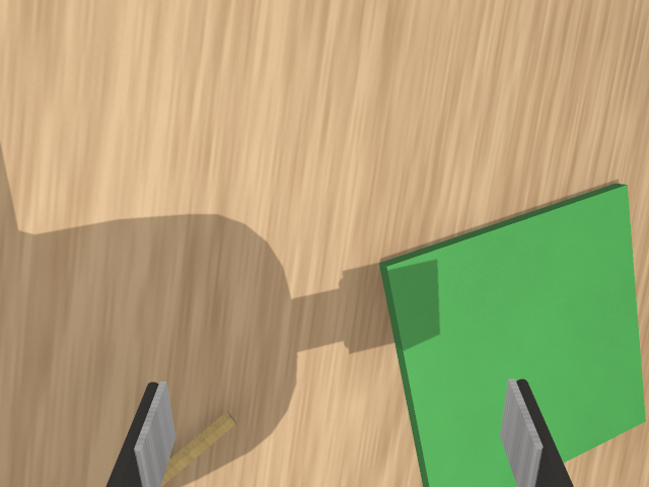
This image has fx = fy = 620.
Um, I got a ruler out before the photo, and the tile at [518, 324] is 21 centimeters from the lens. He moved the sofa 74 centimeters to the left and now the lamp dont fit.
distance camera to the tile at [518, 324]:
21 centimeters.
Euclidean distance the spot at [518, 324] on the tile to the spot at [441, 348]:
3 centimeters.
